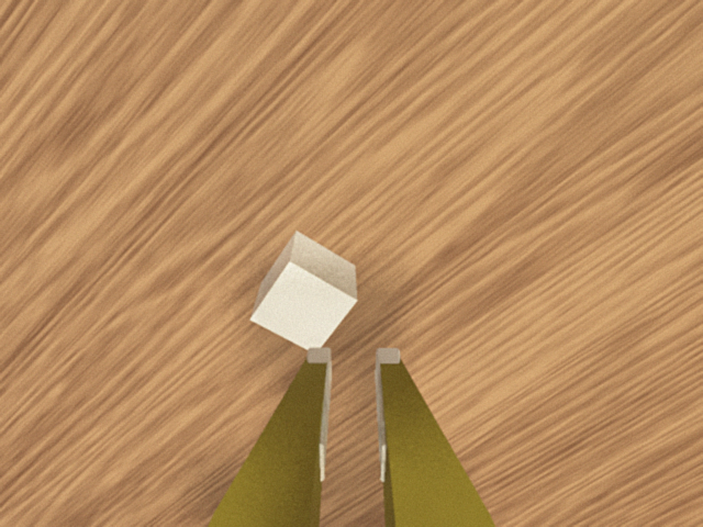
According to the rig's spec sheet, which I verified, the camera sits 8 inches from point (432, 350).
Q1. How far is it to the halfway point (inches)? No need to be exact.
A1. 4 inches

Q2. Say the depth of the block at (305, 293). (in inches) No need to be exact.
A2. 6 inches

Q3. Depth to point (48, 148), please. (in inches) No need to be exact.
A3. 6 inches

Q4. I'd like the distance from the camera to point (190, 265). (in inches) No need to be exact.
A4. 7 inches

